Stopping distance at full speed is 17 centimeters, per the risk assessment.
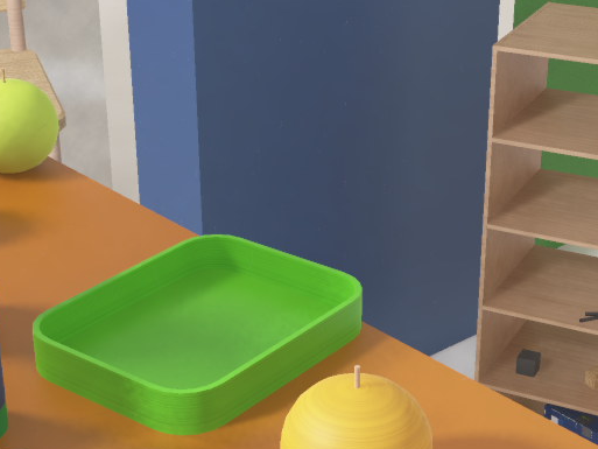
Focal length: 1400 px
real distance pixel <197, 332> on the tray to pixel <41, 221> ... 19 centimeters
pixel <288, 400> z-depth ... 71 centimeters
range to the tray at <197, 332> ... 77 centimeters
